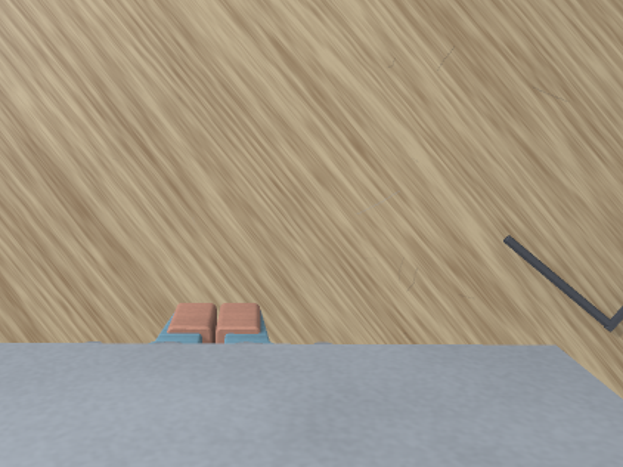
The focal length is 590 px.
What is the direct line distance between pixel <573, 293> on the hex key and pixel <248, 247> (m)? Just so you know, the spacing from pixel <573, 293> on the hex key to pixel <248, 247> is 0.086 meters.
0.086 meters
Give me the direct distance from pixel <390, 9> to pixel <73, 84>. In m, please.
0.09 meters
